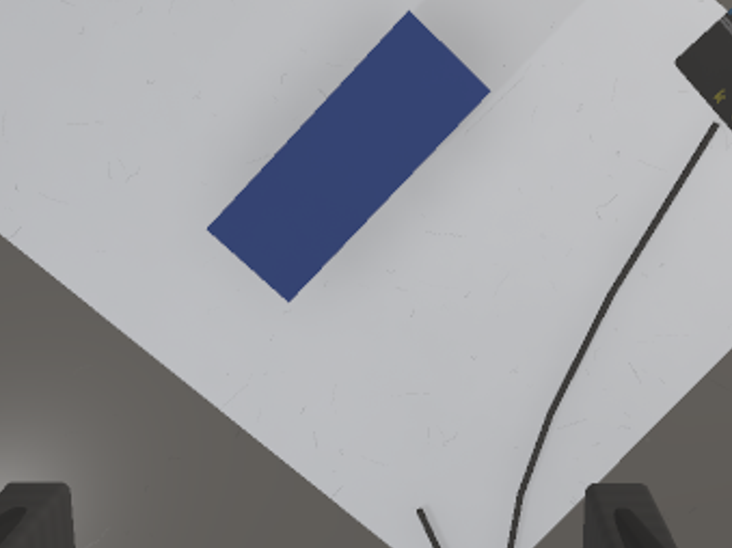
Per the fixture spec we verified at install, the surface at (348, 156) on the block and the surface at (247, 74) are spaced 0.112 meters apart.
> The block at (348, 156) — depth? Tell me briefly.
The depth is 0.464 meters.
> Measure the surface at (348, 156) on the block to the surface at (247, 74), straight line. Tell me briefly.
According to the information above, 0.112 meters.
